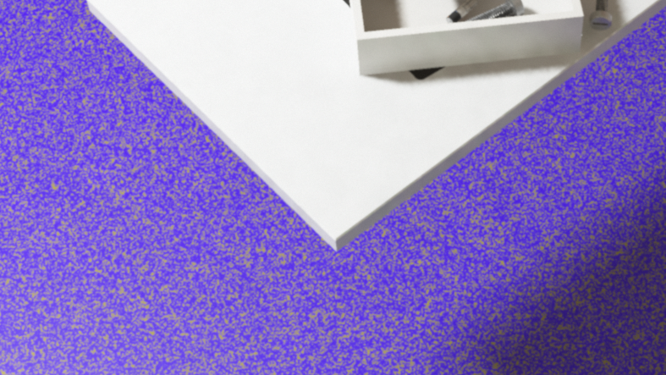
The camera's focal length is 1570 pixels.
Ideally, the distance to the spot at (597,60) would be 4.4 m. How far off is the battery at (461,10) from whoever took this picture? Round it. 2.1 m
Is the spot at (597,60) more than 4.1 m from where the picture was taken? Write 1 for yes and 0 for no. 0
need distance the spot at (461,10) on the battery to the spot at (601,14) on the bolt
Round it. 0.2 m
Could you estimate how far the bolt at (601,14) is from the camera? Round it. 2.1 m
